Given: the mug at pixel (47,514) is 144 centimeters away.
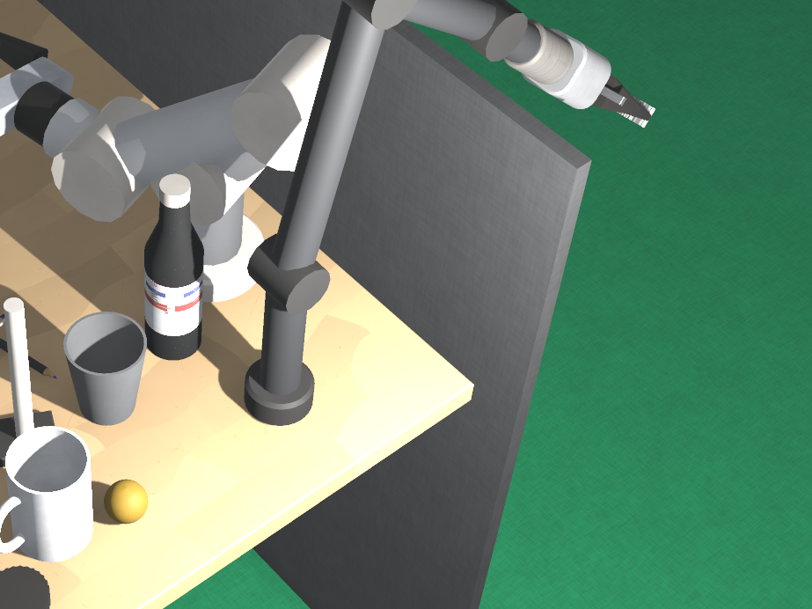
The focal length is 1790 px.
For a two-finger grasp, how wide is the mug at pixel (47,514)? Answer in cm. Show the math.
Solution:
Depth ≈ 144.0 cm, as given
Endpoints: (7, 485), (91, 502)
Size in pixels = √((91 − 7)² + (502 − 485)²) = 86 px
True size = depth × size in pixels / focal length = 144.0 × 86 / 1790 = 6.9 cm
